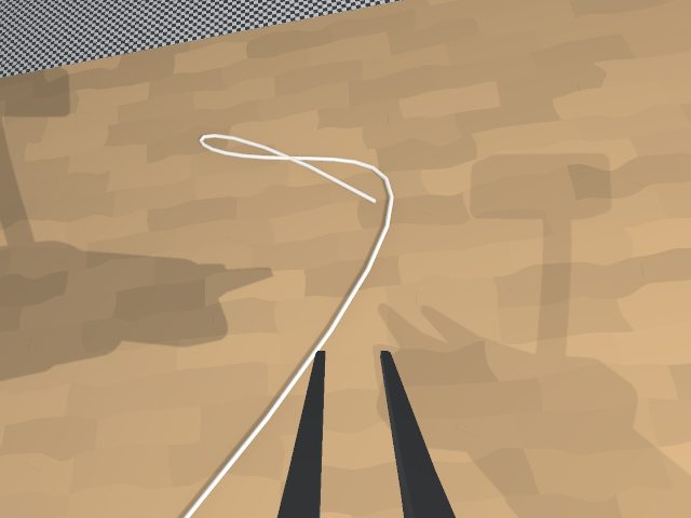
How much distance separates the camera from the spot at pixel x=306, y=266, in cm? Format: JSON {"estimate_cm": 27.5}
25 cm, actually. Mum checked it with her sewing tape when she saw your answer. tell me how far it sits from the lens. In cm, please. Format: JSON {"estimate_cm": 25}
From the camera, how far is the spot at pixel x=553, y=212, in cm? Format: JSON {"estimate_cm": 23.9}
